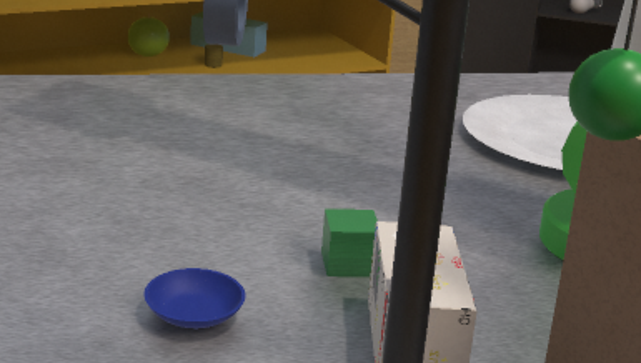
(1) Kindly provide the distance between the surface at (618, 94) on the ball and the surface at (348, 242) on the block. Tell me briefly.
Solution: 35.6 centimeters
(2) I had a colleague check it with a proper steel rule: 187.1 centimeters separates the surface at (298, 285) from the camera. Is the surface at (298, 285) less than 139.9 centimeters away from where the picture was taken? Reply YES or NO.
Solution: NO.
